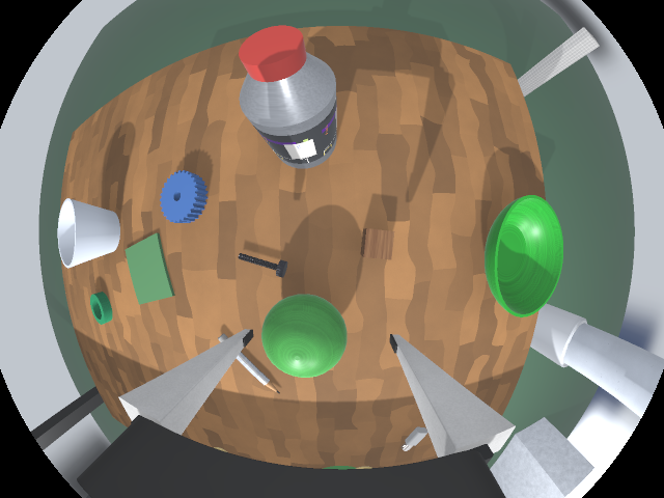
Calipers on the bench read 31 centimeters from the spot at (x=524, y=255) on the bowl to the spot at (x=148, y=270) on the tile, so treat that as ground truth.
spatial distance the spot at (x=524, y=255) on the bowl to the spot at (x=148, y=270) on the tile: 31 centimeters
